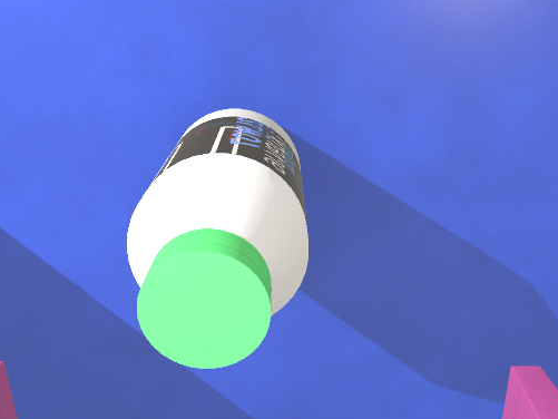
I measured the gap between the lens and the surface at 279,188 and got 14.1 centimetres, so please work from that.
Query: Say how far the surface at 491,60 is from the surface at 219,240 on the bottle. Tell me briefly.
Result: I get 12.3 centimetres.
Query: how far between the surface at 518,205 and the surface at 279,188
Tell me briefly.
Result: I get 11.2 centimetres.
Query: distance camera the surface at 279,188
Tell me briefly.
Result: That's 14.1 centimetres.
